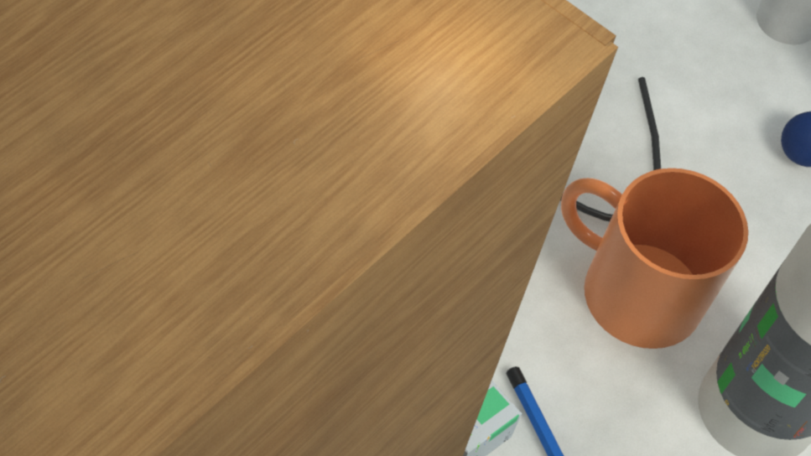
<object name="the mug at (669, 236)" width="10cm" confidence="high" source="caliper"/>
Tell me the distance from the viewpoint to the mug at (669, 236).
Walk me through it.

True size = 10.0 cm (from the question)
Edge pixels: (590, 267), (745, 248)
Apparent size = sqrt((745 - 590)^2 + (267 - 248)^2) = 156 px
Focal length ≈ 1380 px
Depth = focal length * true size / apparent size = 1380 * 10.0 / 156 = 88.5 cm
